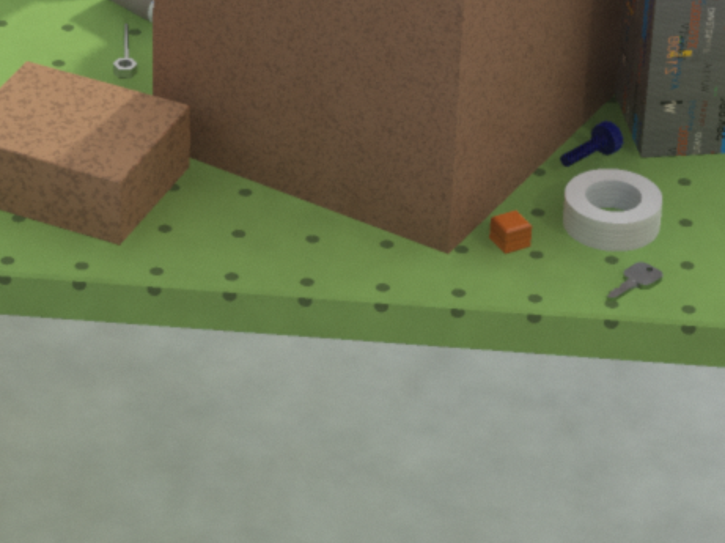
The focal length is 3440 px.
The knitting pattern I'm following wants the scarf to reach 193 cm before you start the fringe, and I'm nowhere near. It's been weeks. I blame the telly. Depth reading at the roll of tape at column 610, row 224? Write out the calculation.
Actual size ≈ 5.3 cm
Opposite edges: (565, 205), (659, 214)
Apparent size = √((659 - 565)² + (214 - 205)²) = 94 px
Depth = focal length · actual size / apparent size = 3440 · 5.3 / 94 = 194.0 cm
